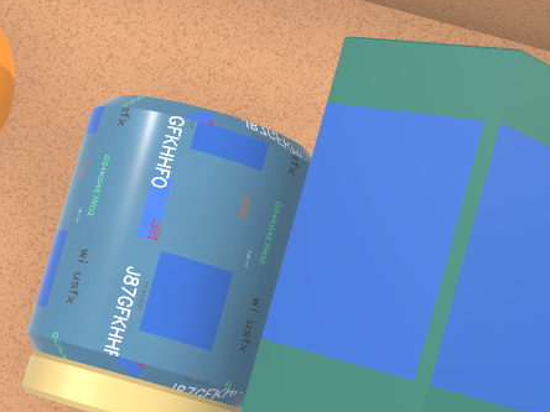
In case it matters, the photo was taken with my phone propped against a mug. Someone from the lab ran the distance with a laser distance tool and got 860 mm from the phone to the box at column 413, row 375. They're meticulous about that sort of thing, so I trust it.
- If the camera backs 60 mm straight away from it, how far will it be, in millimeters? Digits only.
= 920
